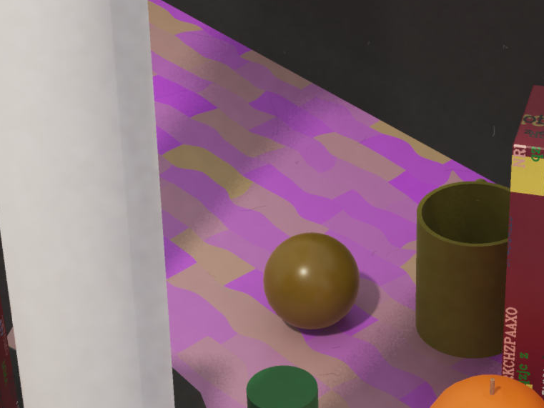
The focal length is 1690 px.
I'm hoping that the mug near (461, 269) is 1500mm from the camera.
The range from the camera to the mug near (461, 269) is 1021mm.
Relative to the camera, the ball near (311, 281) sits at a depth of 1049mm.
